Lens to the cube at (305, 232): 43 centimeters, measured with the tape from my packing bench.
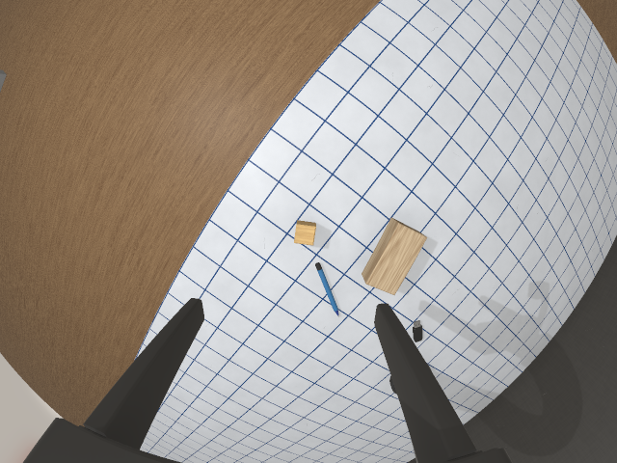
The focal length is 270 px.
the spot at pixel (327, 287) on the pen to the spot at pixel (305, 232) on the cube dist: 11.7 centimeters
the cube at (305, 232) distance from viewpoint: 43 centimeters
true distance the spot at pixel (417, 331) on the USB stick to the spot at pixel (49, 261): 268.9 centimeters
